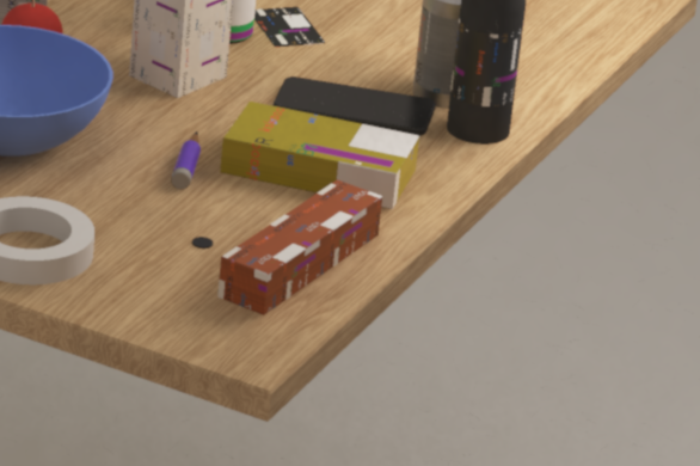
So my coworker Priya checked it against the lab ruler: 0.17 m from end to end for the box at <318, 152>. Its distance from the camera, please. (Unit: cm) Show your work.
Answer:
Actual size ~ 17.0 cm (from the question)
Edge pixels: (226, 134), (412, 173)
Size in pixels = sqrt((412 - 226)**2 + (173 - 134)**2) = 190 px
Focal length ~ 3450 px
Distance = focal length * actual size / size in pixels = 3450 * 17.0 / 190 = 308.7 cm
